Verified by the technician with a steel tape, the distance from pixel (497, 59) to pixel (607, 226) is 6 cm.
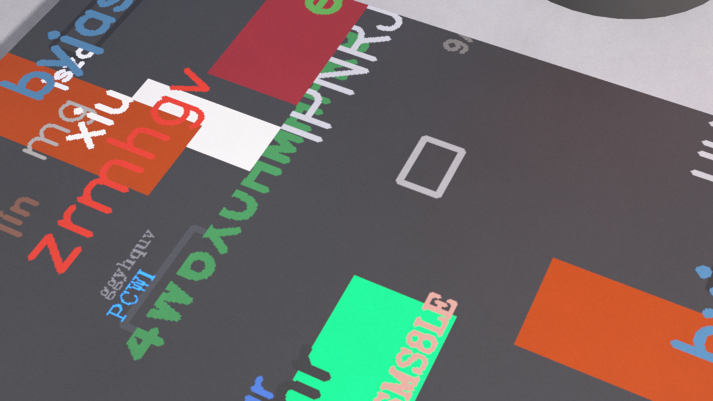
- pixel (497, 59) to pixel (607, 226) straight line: 6 cm.
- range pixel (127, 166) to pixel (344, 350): 8 cm.
